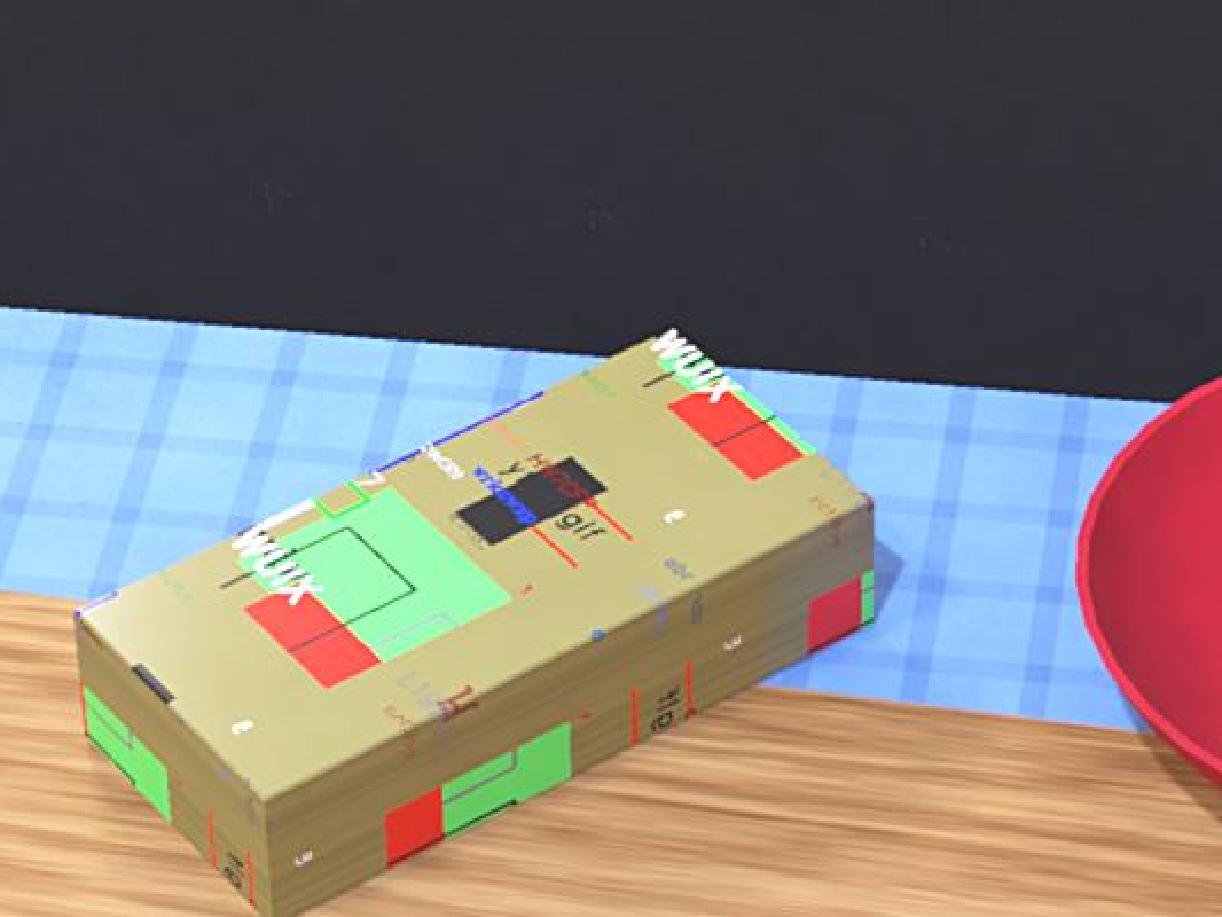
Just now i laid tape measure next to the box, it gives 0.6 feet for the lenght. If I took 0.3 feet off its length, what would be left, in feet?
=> It works out to 0.3 feet.
